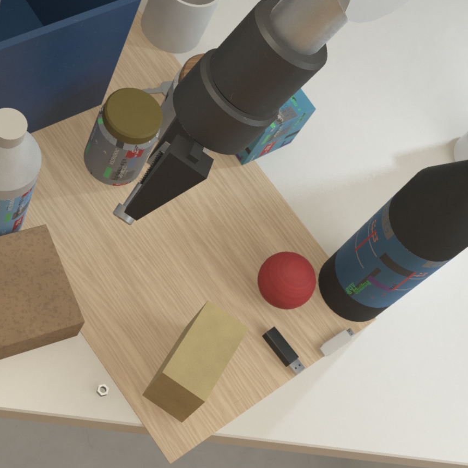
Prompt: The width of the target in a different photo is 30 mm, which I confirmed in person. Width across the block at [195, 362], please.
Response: 48 mm

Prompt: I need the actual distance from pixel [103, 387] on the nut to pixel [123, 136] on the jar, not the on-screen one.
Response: 230 mm

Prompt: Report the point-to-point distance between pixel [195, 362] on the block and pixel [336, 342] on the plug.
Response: 186 mm

